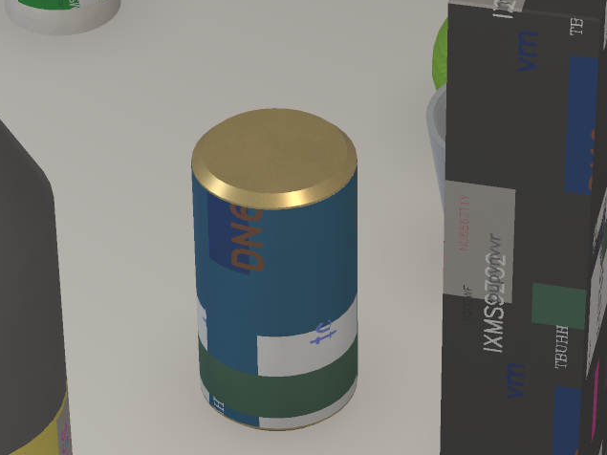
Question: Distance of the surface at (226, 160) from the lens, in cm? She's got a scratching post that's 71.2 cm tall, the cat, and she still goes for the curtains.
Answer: It's about 126 cm away.

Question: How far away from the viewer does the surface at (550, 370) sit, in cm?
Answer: I'd say 112.6 cm.

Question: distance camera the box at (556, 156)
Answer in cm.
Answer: I'd estimate 107 cm.

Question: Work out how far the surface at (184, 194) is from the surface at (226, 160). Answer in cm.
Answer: roughly 18.9 cm

